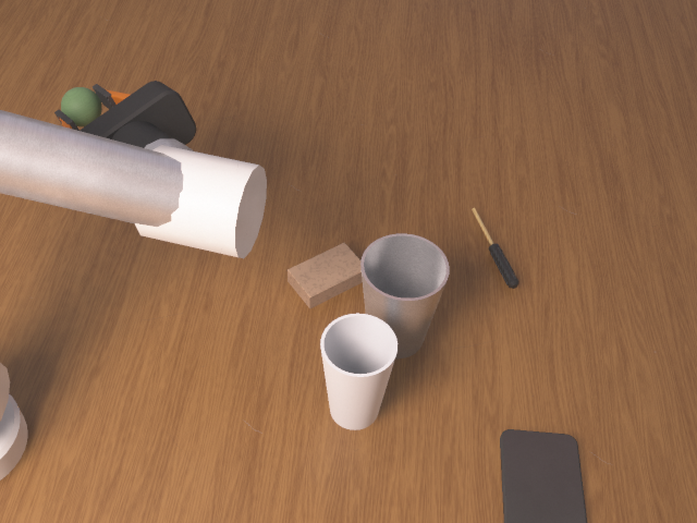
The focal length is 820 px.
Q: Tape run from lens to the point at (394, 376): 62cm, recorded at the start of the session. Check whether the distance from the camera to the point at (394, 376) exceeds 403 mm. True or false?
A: true
